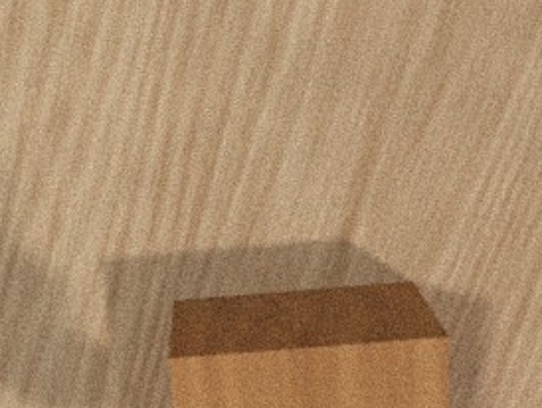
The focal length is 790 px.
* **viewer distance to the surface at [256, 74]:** 158 millimetres
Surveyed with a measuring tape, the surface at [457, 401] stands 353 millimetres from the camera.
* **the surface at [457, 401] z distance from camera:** 353 millimetres
